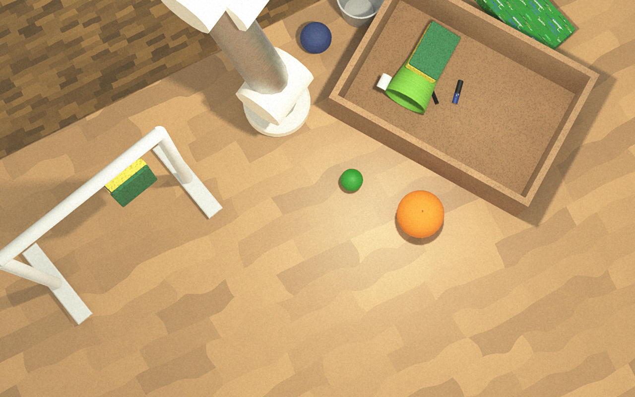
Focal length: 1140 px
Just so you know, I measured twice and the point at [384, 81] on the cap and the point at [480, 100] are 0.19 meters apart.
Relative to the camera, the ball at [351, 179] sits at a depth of 1.98 meters.
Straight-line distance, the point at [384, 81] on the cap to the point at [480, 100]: 0.19 meters.
